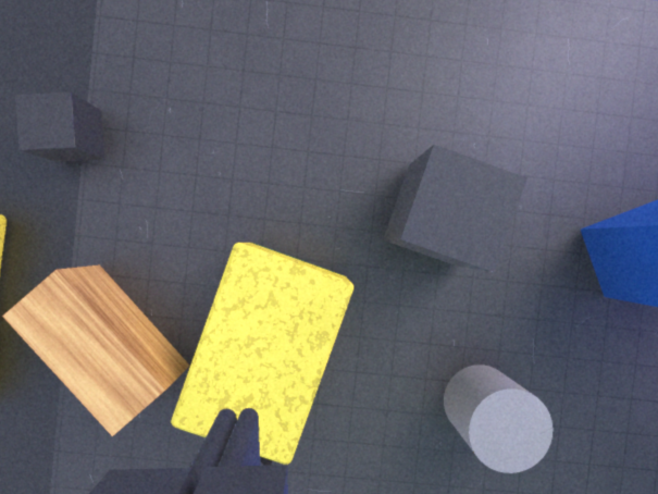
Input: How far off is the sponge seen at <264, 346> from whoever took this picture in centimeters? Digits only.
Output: 18.8
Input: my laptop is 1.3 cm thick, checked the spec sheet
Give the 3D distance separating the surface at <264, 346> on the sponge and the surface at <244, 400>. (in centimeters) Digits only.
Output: 2.9
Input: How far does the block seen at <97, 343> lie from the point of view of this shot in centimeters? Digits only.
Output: 18.7
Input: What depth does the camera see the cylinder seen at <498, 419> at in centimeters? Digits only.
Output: 19.5
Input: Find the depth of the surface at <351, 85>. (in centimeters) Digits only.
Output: 22.8
